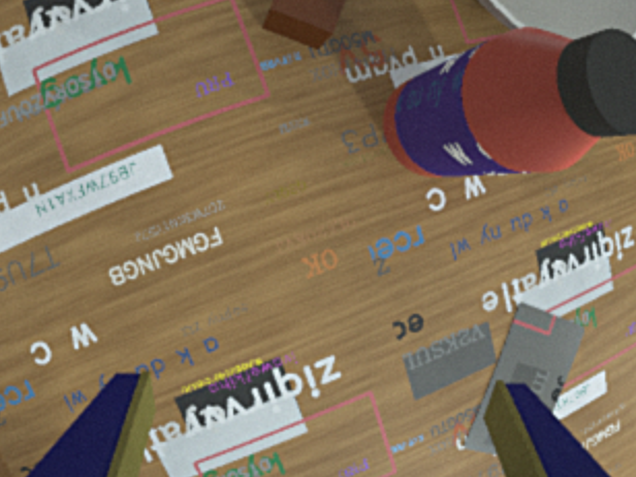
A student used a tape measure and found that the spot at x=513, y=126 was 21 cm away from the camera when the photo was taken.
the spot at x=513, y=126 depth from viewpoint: 21 cm.
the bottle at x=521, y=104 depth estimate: 20.2 cm.
